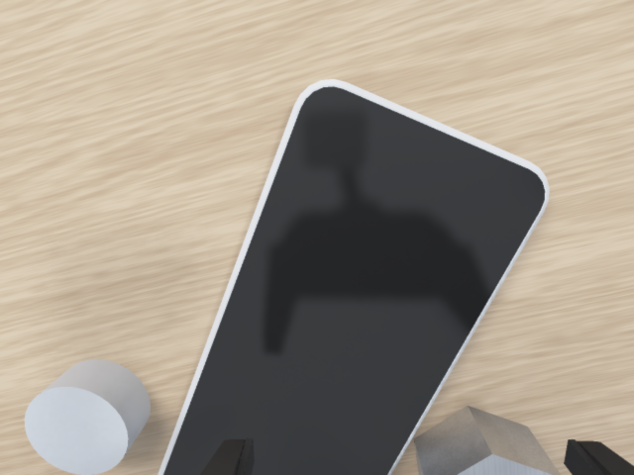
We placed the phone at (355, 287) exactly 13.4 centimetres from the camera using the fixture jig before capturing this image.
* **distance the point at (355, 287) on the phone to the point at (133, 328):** 9.5 centimetres
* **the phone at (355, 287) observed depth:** 13.4 centimetres
